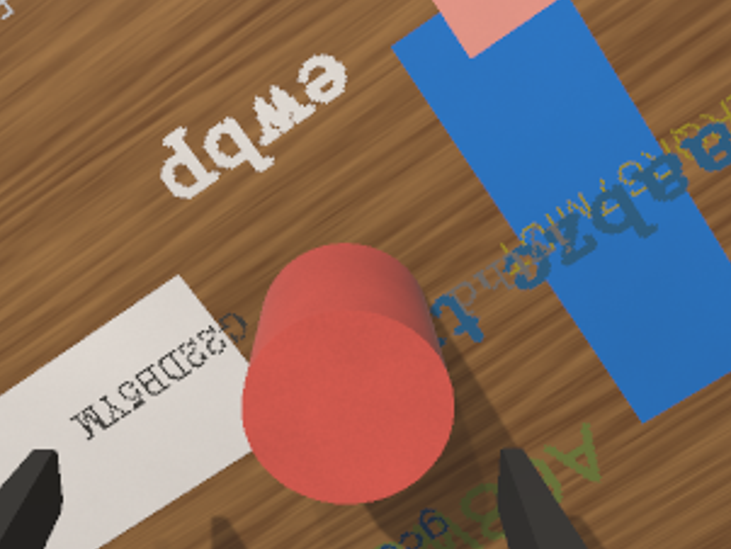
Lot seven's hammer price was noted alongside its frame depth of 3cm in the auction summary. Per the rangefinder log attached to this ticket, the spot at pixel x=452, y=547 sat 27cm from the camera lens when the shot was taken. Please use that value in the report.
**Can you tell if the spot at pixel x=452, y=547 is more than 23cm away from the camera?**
Yes.

